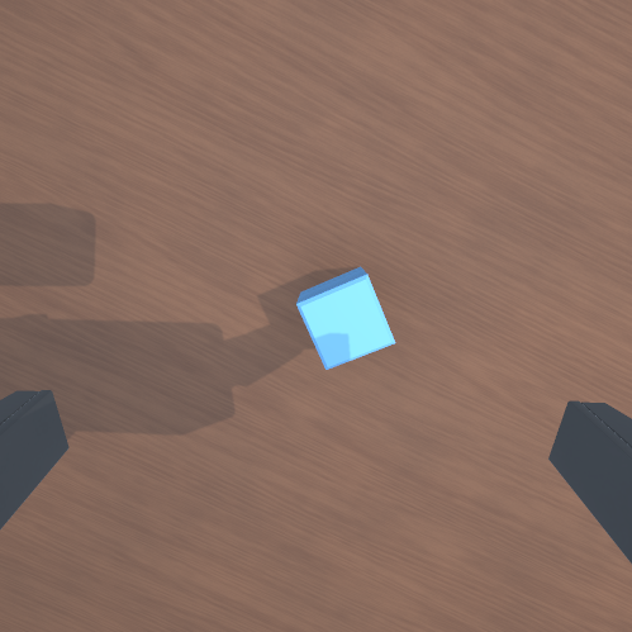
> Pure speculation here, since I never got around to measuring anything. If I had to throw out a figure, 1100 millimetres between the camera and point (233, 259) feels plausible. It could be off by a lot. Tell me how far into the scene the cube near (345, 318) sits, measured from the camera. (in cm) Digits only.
13.4
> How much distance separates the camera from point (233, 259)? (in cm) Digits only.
15.9
